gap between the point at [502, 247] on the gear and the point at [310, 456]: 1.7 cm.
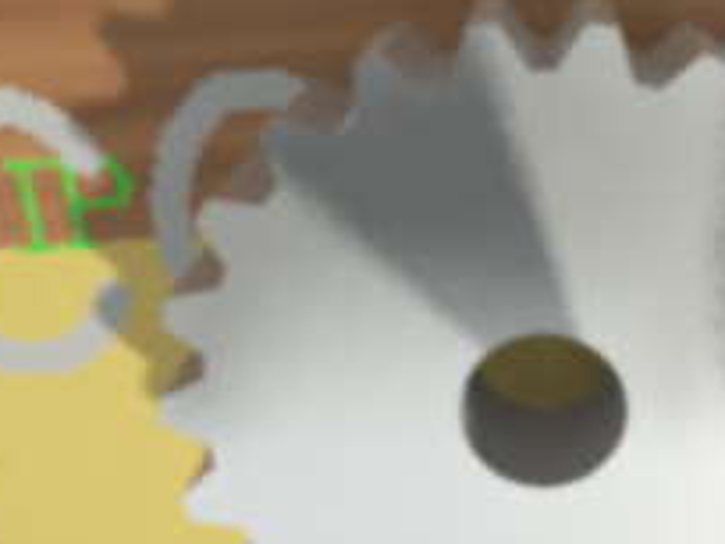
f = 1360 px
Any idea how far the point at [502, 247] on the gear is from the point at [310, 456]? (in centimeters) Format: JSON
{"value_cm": 1.7}
